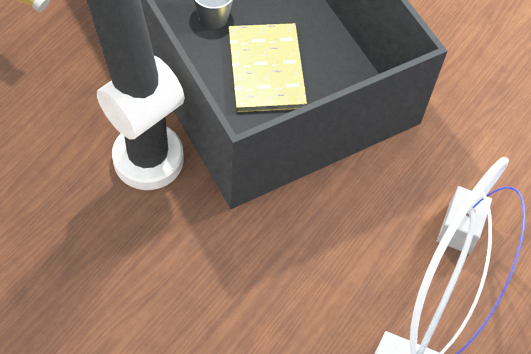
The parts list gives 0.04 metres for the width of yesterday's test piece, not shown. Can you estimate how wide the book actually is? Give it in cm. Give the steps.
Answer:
Distance from the camera ≈ 166.6 cm
Endpoints: (232, 70), (300, 64)
Apparent size = √((300 − 232)² + (70 − 64)²) = 68 px
Focal length ≈ 880 px
Actual size = distance from the camera × apparent size ÷ focal length = 166.6 × 68 ÷ 880 = 12.9 cm
